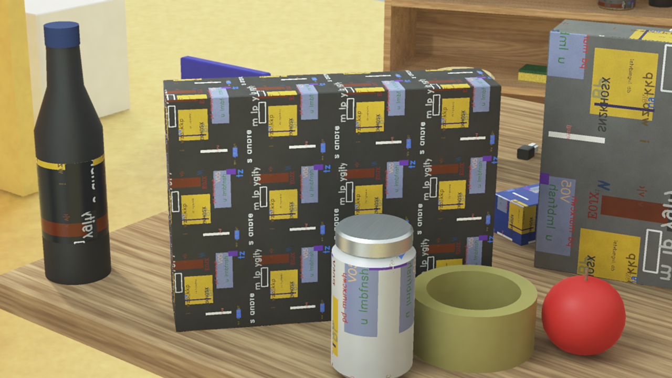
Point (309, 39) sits 581.5 centimetres from the camera.
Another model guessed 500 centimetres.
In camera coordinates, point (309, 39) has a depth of 581.5 centimetres.
